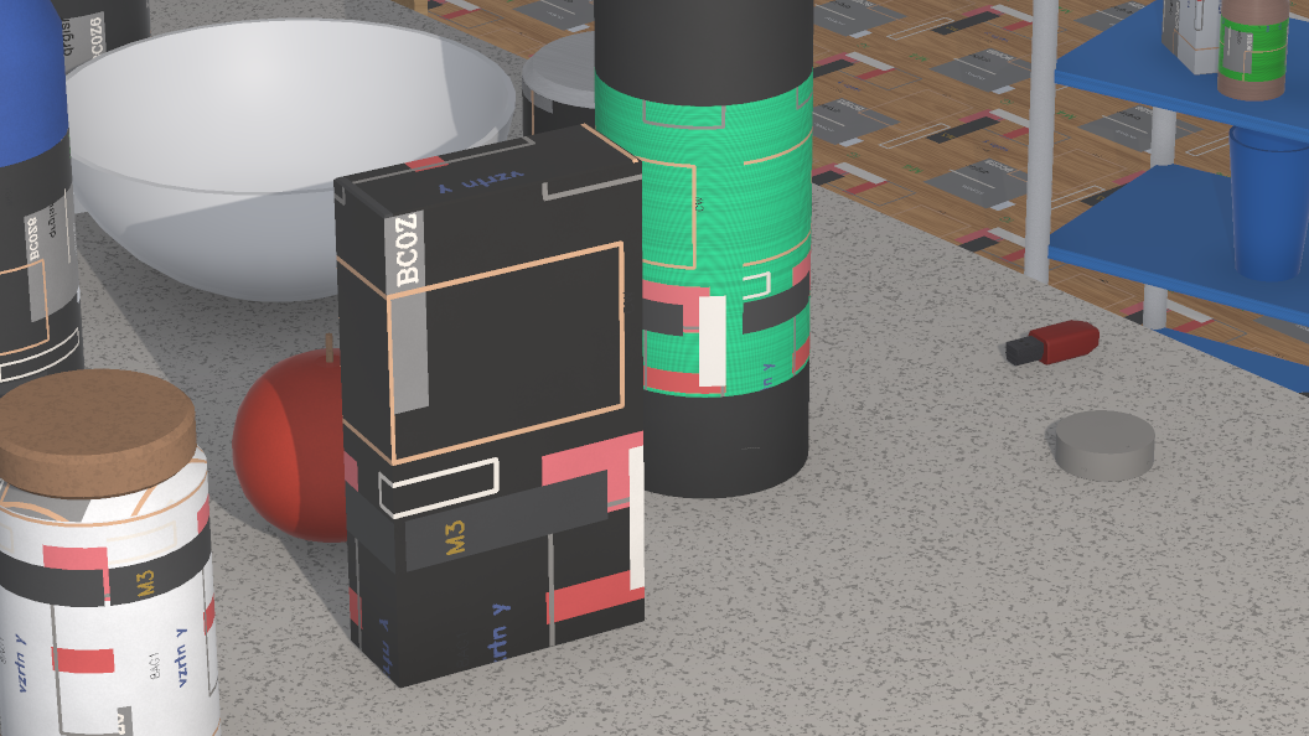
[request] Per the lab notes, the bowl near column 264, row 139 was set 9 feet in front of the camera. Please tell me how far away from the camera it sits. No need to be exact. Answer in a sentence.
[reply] The answer is 9 feet.
